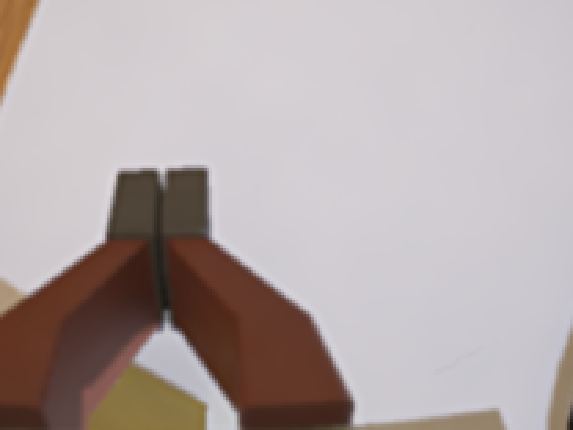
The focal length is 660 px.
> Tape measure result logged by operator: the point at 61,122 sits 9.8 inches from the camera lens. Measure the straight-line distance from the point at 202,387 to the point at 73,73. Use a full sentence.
The segment joining the point at 202,387 and the point at 73,73 has a length of 5.5 inches.
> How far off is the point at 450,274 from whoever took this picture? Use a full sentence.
The range from the camera to the point at 450,274 is 10.7 inches.
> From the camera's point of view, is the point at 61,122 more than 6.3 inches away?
Yes.
